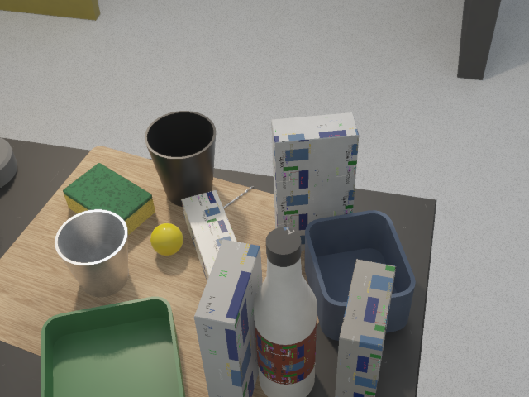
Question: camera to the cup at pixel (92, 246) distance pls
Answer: 88 centimeters.

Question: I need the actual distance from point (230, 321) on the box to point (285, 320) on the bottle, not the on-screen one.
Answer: 6 centimeters.

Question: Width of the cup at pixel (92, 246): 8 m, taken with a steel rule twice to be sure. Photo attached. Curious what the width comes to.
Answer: About 8 centimeters, going by the photo. Is 8 m a typo?

